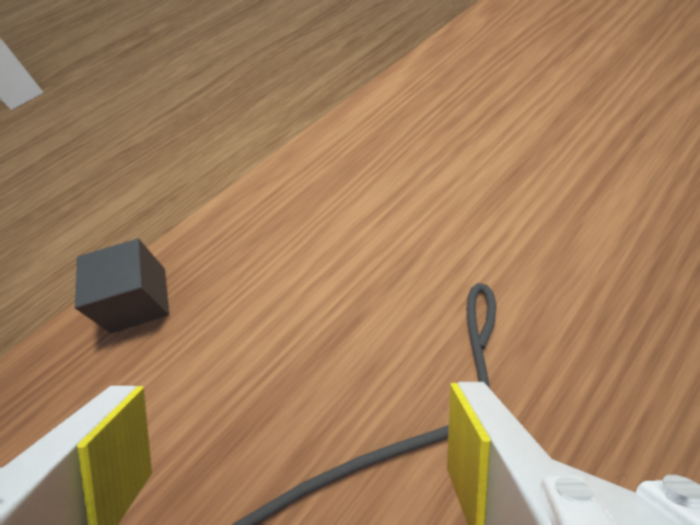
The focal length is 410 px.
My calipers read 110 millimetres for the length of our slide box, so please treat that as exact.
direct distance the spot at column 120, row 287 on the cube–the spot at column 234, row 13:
2356 millimetres.
